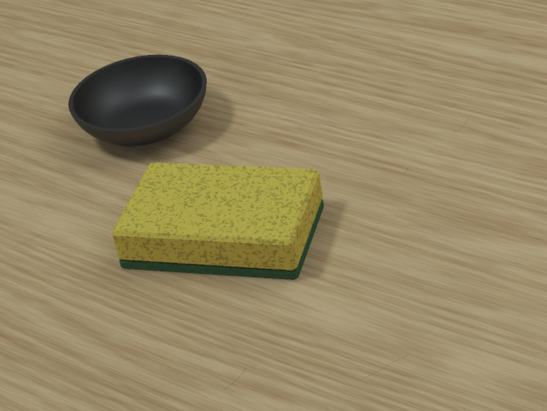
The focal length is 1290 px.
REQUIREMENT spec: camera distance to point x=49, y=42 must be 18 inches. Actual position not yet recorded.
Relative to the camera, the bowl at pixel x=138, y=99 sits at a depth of 33.9 inches.
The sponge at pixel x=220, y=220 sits 27.8 inches from the camera.
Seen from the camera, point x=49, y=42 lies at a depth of 37.5 inches.
